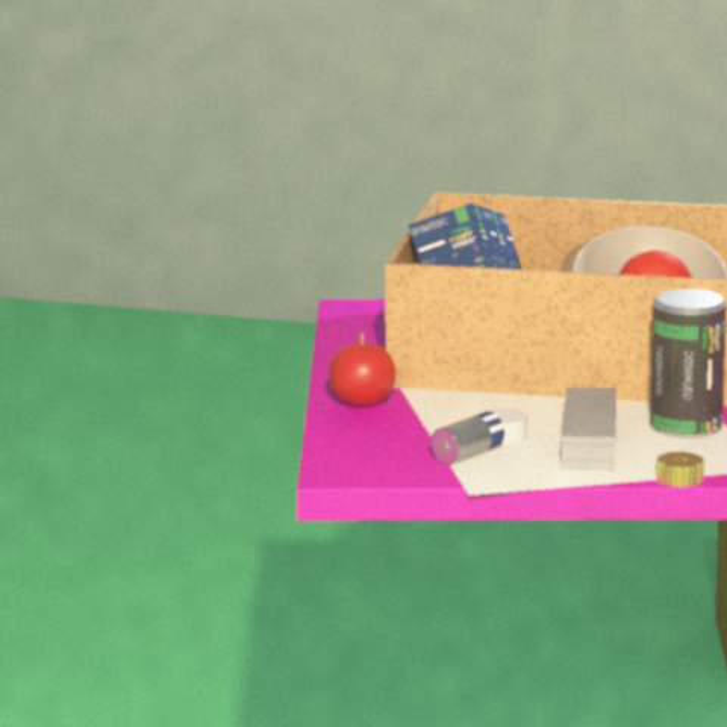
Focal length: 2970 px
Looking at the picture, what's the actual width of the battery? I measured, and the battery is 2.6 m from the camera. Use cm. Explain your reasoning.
Distance = 260.0 cm (as stated)
Edges: (461, 420), (473, 454)
Apparent span = √((473 - 461)² + (454 - 420)²) = 36 px
True span = distance × apparent span / focal length = 260.0 × 36 / 2970 = 3.2 cm
